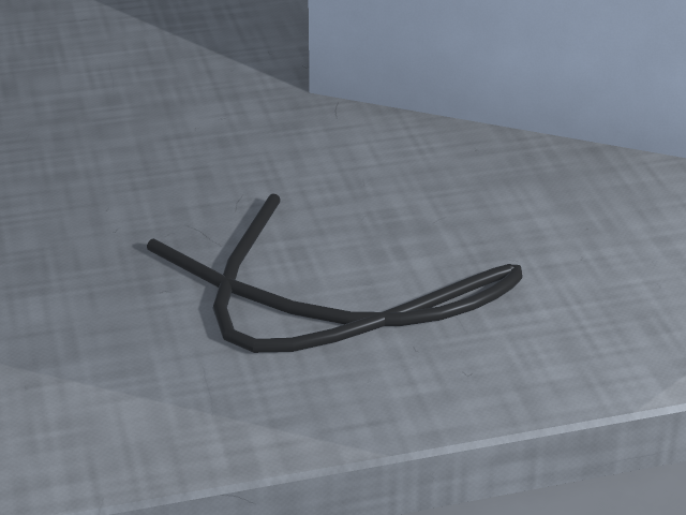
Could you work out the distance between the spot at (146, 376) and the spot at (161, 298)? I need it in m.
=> 0.051 meters
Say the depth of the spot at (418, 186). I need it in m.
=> 0.732 meters
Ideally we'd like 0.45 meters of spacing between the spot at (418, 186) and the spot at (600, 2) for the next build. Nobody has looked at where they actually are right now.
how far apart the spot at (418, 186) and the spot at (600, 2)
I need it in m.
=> 0.117 meters
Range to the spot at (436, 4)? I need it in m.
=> 0.754 meters
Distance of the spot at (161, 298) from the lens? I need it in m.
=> 0.66 meters
